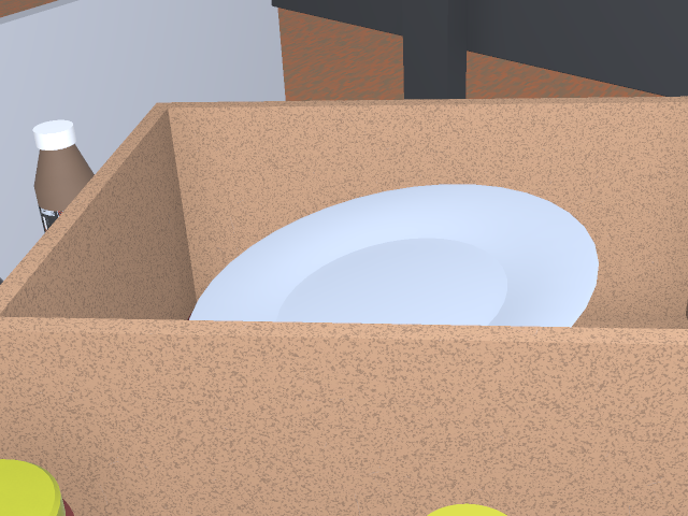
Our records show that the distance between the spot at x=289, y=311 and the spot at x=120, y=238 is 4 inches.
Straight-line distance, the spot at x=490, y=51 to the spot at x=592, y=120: 7 inches.
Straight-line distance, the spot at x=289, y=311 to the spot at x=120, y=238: 4 inches.
